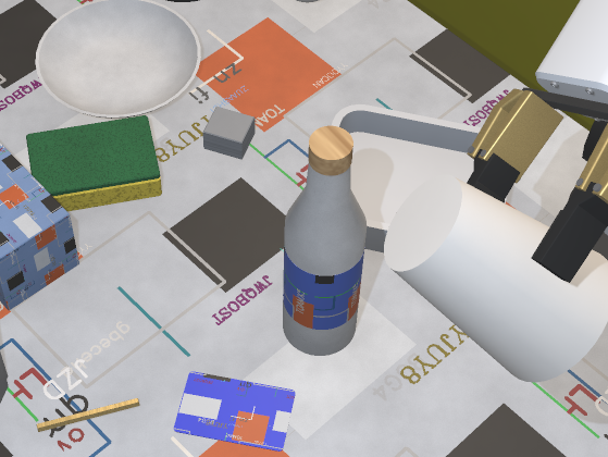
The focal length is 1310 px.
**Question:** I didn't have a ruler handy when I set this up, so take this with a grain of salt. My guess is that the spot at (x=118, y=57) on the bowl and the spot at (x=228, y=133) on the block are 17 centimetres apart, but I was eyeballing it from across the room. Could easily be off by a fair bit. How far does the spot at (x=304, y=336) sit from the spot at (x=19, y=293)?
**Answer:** 23.5 centimetres.

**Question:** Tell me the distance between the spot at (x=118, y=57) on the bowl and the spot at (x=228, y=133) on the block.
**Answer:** 15.4 centimetres.

